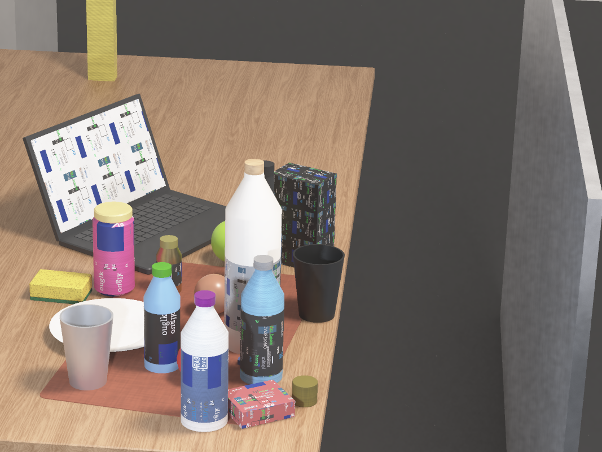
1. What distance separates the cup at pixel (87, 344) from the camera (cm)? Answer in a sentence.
In camera coordinates, the cup at pixel (87, 344) has a depth of 260 cm.
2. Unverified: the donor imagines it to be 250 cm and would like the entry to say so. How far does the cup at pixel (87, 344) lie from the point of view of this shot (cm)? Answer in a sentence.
Along the camera's viewing axis, the cup at pixel (87, 344) is 260 cm out.
